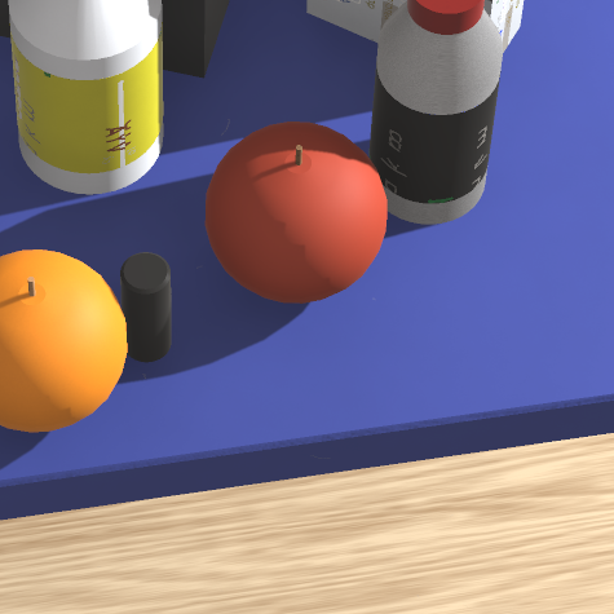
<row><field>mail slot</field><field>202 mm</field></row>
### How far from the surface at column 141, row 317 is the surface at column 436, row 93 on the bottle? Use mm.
146 mm

